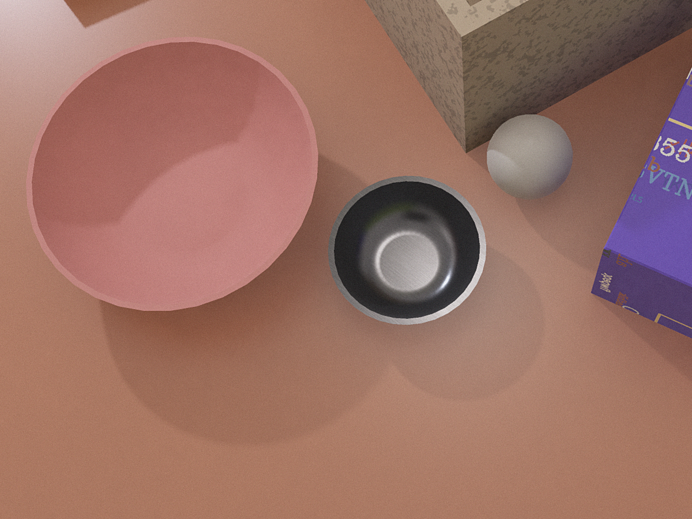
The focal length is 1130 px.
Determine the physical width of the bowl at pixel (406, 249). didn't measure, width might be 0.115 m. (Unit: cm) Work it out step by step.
Distance from the camera ~ 55.8 cm
Endpoints: (328, 250), (485, 250)
Size in the image = 485 - 328 = 157 px
True size = distance from the camera * size in the image / focal length = 55.8 * 157 / 1130 = 7.8 cm
